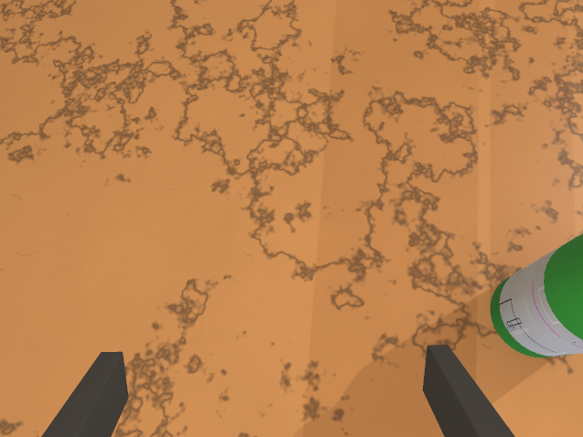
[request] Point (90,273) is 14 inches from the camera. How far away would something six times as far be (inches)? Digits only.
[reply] 84
